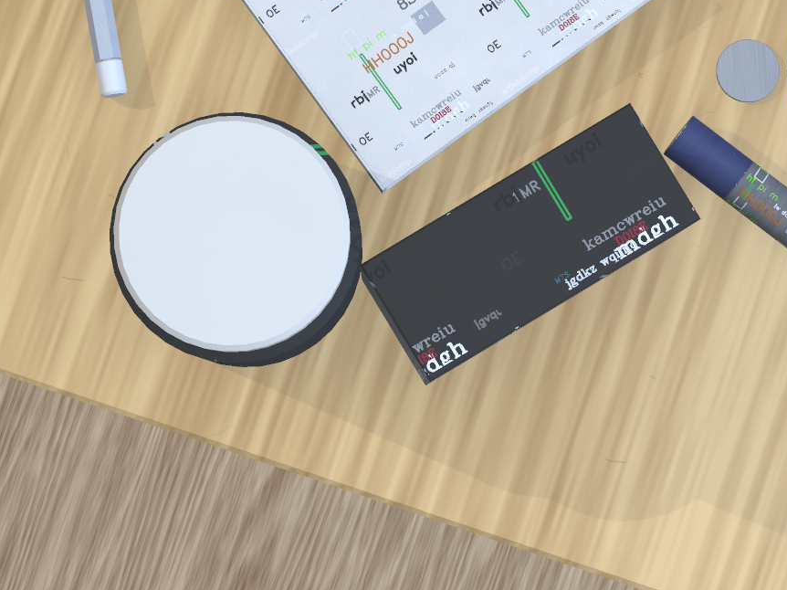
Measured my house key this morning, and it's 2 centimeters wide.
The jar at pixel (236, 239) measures 8.7 centimeters across.
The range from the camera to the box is 82.5 centimeters.
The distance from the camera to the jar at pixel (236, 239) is 82 centimeters.
